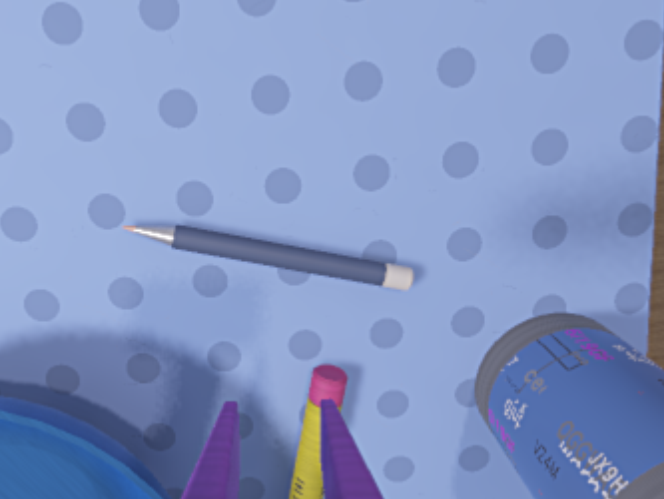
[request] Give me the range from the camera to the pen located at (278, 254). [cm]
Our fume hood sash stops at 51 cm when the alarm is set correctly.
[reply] Approximately 21.1 cm.
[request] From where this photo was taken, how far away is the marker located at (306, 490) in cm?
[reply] It's about 24.1 cm away.
